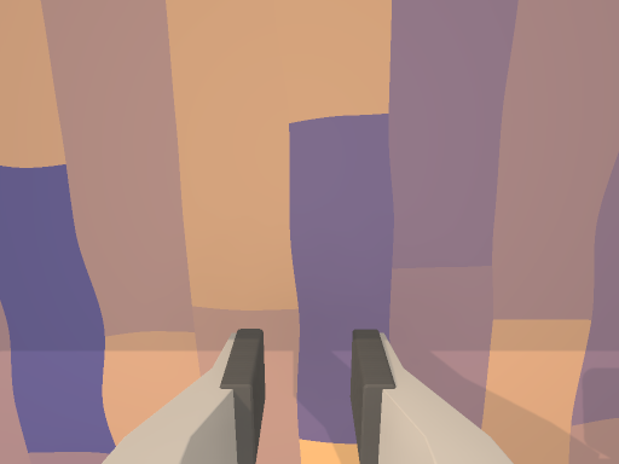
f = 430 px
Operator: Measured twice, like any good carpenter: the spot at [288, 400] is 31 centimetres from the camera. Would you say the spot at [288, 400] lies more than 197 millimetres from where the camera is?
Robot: Yes
